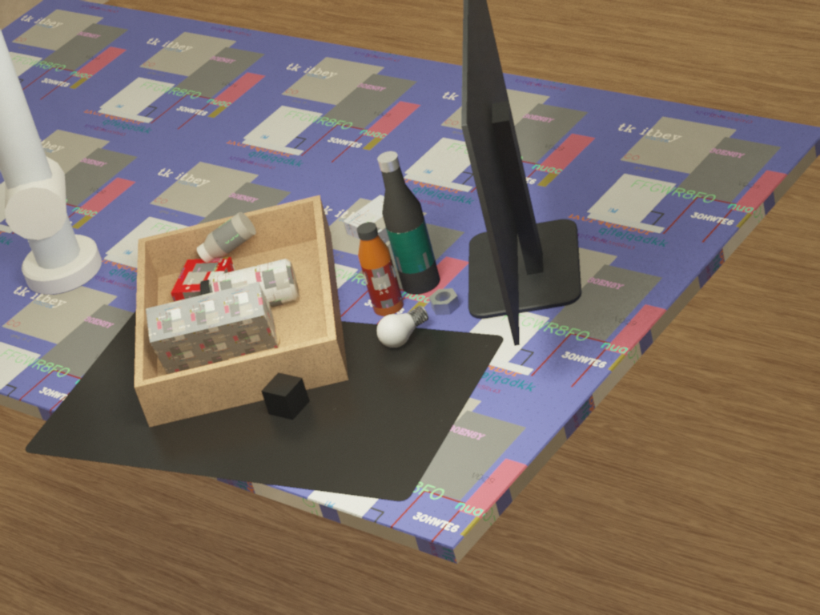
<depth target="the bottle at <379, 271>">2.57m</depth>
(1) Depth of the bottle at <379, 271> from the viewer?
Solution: 2.57m
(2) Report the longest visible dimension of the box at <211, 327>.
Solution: 0.15m
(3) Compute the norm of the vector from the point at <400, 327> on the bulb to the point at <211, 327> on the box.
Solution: 0.23m
